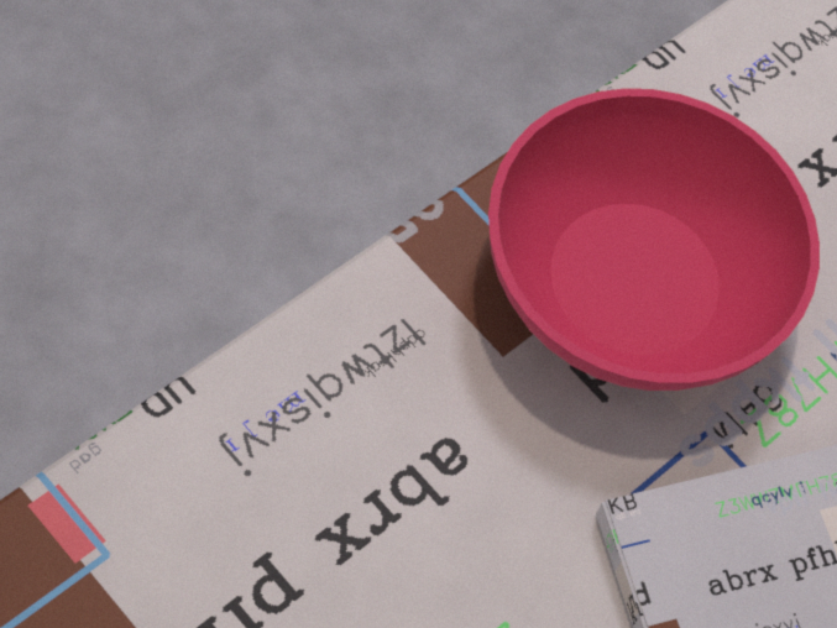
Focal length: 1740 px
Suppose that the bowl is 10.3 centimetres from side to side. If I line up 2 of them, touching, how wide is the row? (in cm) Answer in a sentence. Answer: That would be 20.6 centimetres.
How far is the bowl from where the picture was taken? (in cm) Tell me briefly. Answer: 56.5 centimetres.
